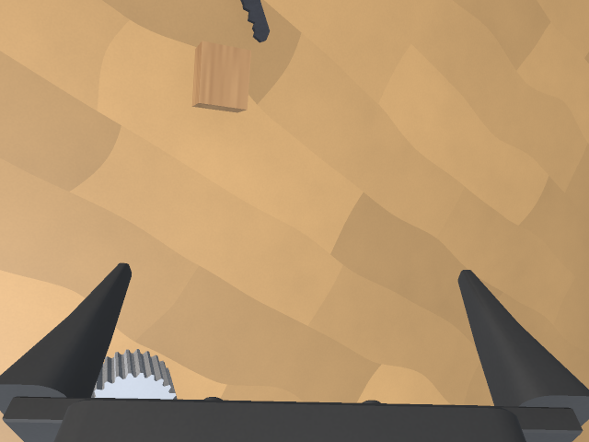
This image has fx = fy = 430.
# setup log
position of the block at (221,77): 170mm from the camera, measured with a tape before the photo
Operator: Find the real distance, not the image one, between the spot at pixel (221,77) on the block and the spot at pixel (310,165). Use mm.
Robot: 59
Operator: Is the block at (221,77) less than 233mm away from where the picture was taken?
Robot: yep
